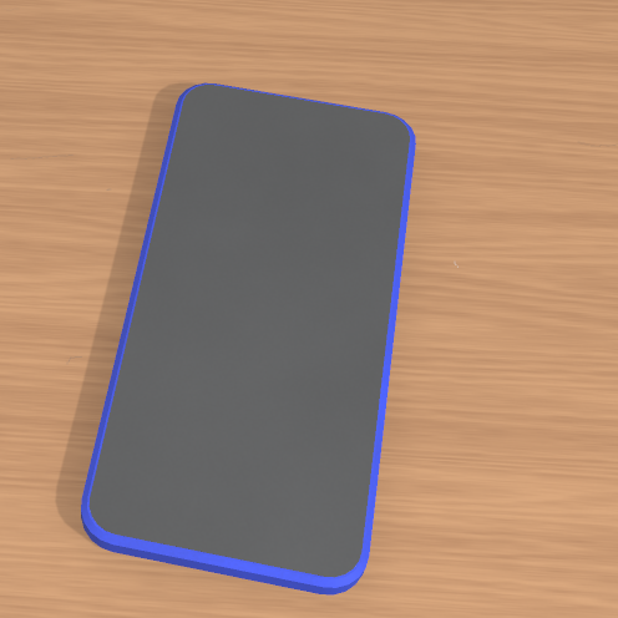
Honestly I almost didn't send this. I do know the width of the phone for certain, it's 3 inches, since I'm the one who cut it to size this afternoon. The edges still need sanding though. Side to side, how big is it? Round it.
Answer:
3 inches
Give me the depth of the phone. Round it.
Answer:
roughly 15 inches
